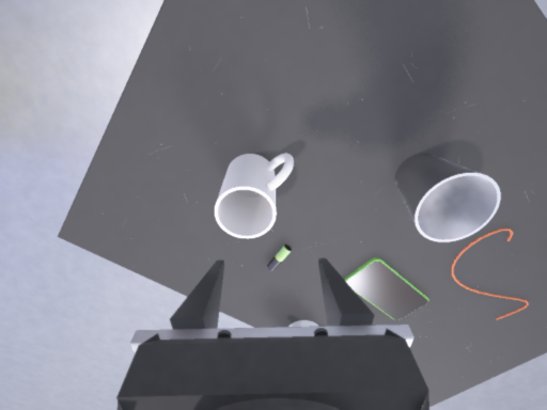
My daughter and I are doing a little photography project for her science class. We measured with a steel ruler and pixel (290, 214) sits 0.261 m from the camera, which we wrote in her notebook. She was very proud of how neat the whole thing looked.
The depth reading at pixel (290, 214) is 0.261 m.
